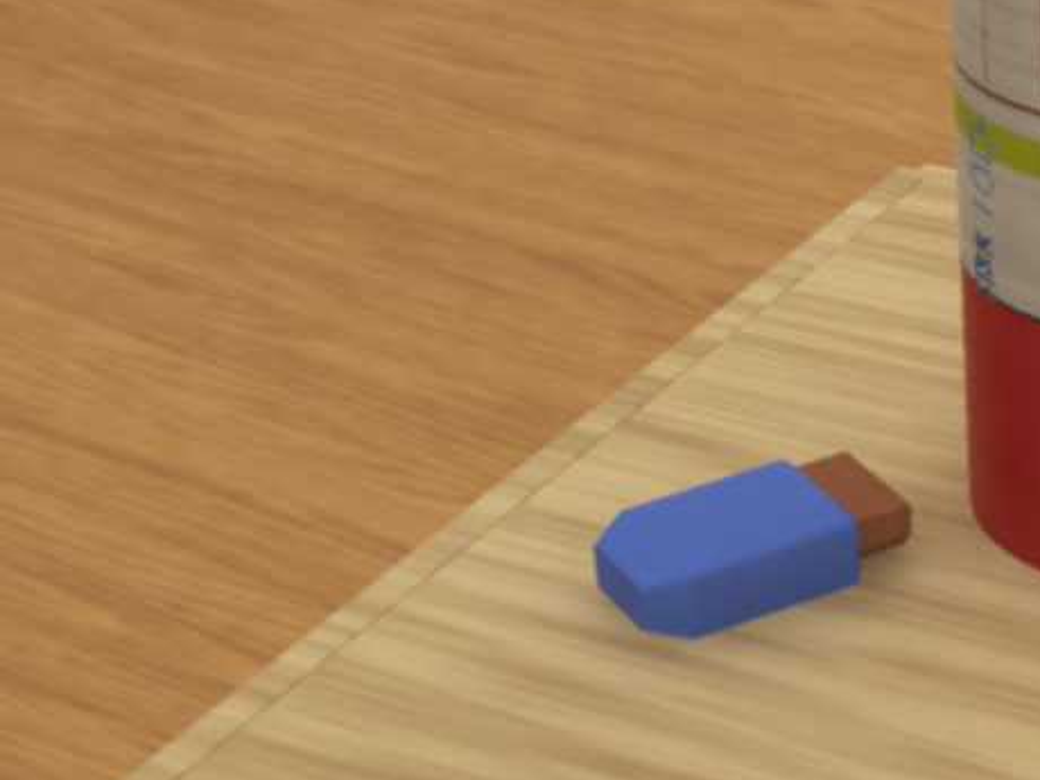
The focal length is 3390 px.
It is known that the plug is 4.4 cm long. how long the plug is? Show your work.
True span = 4.4 cm (as stated)
There's nothing to calculate: the length is 4.4 cm.
